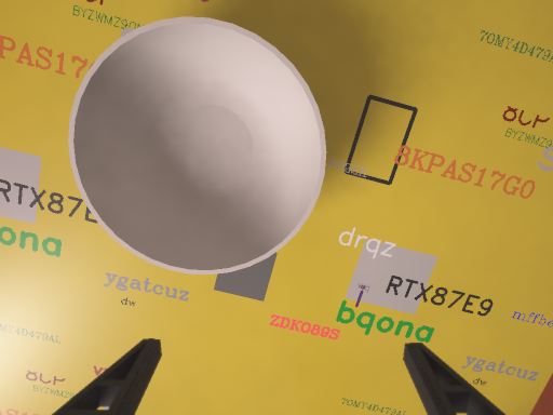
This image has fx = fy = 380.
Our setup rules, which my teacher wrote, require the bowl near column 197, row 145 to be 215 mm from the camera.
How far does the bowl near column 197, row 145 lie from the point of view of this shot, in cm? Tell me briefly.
Approximately 25.7cm.
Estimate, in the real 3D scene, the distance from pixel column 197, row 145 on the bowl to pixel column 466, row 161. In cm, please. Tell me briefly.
About 18.9cm.
